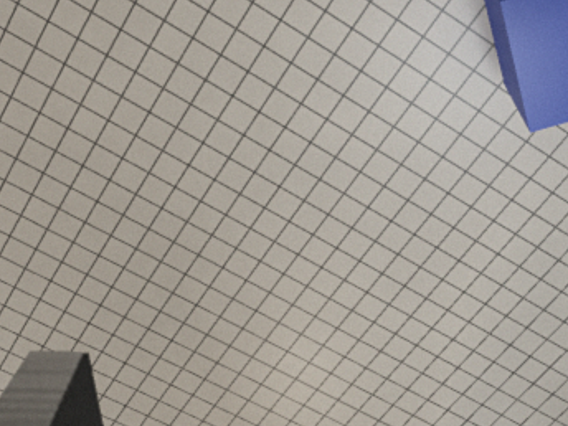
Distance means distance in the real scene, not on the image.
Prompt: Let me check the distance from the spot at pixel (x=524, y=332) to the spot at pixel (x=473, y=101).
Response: about 8.5 centimeters

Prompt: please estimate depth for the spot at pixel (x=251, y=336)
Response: about 25.9 centimeters

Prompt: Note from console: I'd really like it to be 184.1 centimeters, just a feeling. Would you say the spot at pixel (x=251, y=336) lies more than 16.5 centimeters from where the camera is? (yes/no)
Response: yes

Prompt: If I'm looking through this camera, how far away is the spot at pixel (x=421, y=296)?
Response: about 24.7 centimeters

